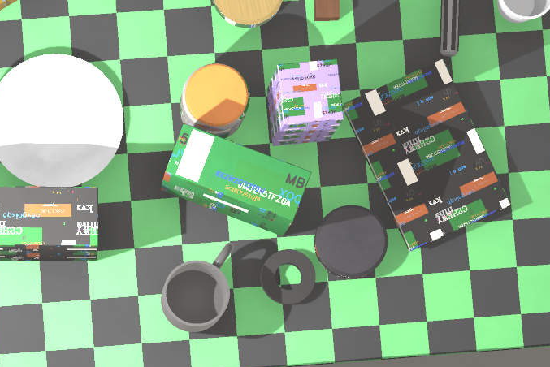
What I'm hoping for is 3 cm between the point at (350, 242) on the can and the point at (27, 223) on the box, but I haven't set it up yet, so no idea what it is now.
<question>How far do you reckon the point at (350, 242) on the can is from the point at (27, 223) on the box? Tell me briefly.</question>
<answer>Straight line: 41 cm.</answer>
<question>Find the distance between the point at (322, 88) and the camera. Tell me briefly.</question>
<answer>Maybe 378 cm.</answer>
